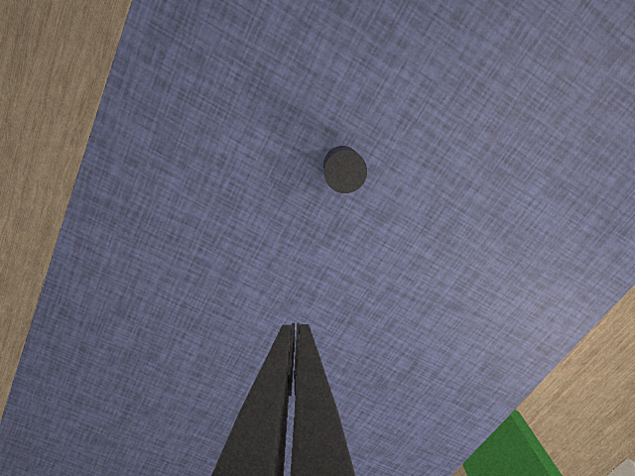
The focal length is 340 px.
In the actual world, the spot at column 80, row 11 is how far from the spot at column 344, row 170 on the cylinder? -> around 132.7 centimeters
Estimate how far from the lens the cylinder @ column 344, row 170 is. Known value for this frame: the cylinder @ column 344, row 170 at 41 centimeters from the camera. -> 41 centimeters
